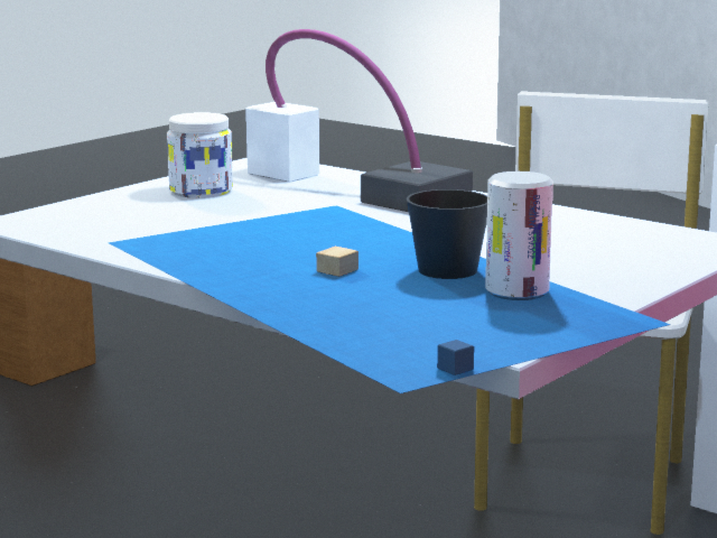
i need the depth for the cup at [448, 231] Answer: 1.51 m.
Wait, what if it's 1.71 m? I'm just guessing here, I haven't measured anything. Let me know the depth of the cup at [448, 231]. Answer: 1.51 m.
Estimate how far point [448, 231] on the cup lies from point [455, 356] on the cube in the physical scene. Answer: 0.29 m.
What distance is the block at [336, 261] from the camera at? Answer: 1.54 m.
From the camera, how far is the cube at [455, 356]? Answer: 1.25 m.
